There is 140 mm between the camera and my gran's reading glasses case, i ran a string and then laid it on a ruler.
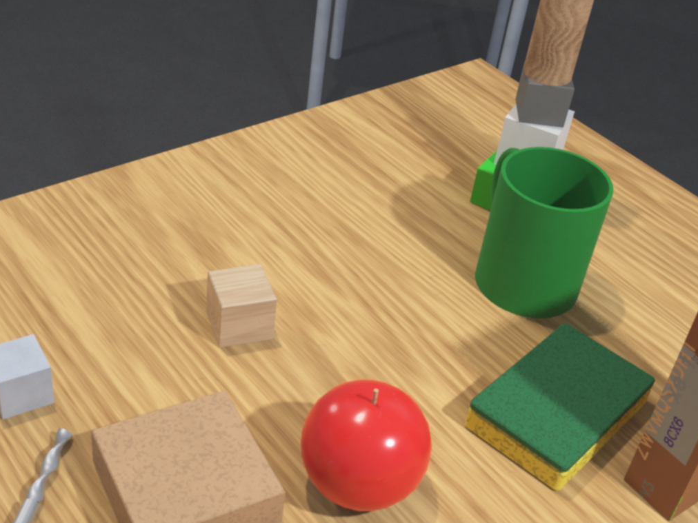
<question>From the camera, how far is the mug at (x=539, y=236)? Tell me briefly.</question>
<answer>Roughly 709 mm.</answer>
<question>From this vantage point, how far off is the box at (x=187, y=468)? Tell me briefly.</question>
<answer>Close to 576 mm.</answer>
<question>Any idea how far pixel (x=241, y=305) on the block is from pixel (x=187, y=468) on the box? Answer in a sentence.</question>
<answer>I'd say 133 mm.</answer>
